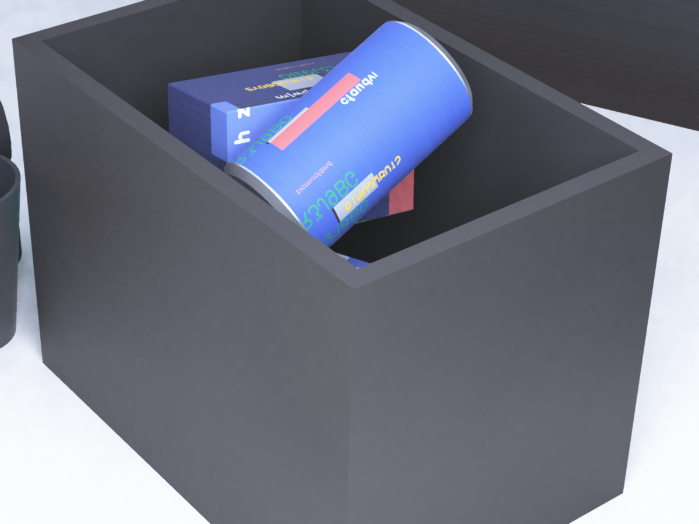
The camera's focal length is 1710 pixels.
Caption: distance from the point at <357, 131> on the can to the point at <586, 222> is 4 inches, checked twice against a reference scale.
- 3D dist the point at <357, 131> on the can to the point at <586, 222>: 4 inches
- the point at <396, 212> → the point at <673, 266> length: 9 inches
